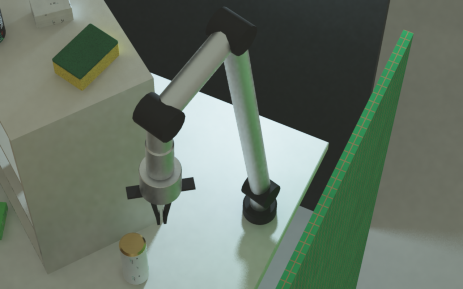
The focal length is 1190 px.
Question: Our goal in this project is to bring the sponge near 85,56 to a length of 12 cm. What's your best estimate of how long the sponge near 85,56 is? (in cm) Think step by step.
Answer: Depth ~ 205.6 cm
Edges: (63, 78), (108, 34)
Span in the image = sqrt((108 - 63)**2 + (78 - 34)**2) = 63 px
Actual span = depth * span in the image / focal length = 205.6 * 63 / 1190 = 10.9 cm
